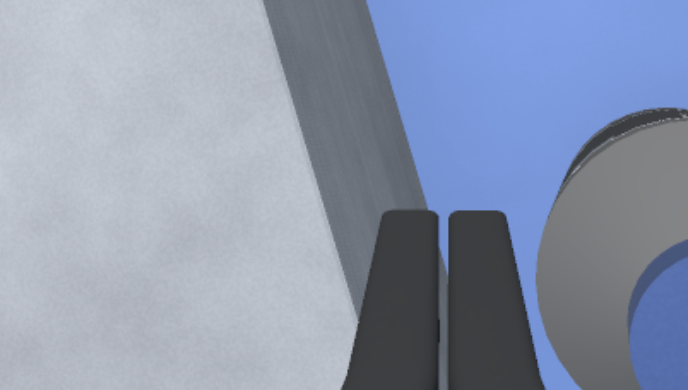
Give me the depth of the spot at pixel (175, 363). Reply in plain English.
The camera is 20.9 cm from the spot at pixel (175, 363).

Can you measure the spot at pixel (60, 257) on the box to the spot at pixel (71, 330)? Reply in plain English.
About 1.7 cm, straight-line.

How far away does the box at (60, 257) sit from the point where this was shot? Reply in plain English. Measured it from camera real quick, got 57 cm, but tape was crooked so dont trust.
21.5 cm or so.

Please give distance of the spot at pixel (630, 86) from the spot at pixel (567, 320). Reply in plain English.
I'd say 11.9 cm.

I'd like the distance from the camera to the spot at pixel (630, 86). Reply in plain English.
I'd say 26.8 cm.

